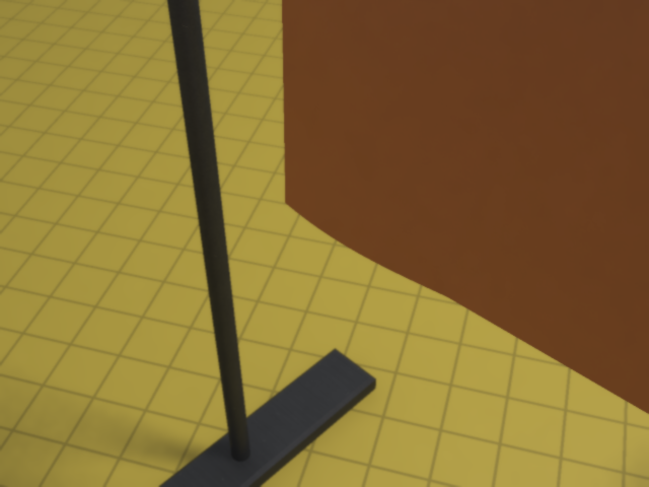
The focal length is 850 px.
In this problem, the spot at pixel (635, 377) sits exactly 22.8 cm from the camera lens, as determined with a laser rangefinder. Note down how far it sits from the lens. That's given as 22.8 cm.
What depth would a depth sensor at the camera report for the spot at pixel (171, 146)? Depth: 77.2 cm.
